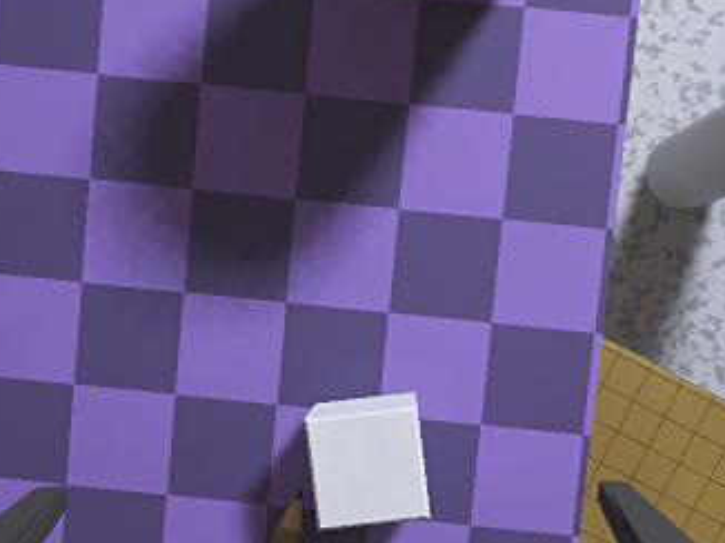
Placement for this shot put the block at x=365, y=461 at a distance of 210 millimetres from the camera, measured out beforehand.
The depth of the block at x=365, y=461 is 210 millimetres.
